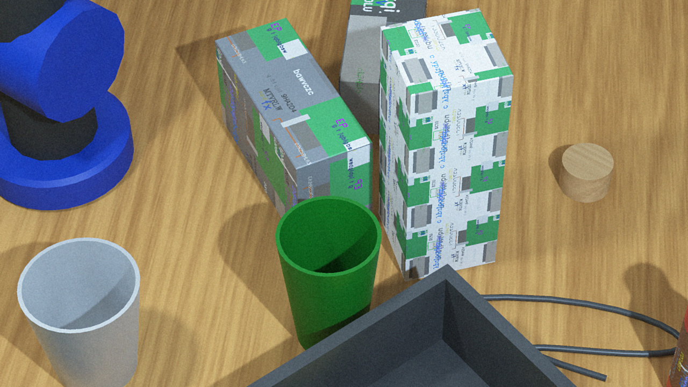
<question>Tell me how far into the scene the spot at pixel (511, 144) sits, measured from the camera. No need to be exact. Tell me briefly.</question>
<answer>124 cm, roughly.</answer>
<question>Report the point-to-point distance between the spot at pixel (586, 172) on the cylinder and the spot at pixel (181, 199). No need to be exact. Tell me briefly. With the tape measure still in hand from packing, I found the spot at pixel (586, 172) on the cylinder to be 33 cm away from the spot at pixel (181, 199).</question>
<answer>33 cm</answer>
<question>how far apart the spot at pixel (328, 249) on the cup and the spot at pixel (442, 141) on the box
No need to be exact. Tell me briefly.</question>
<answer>12 cm</answer>
